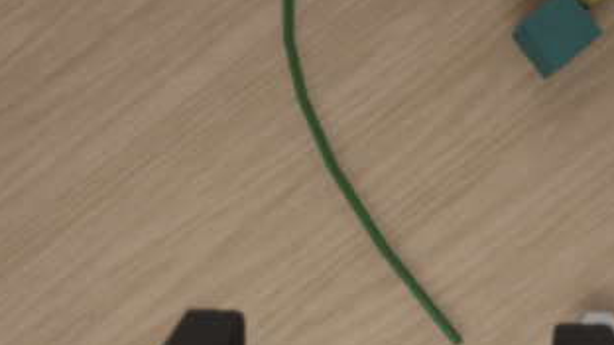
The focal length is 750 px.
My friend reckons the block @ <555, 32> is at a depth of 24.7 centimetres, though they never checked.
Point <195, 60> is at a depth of 33.2 centimetres.
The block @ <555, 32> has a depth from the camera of 29.2 centimetres.
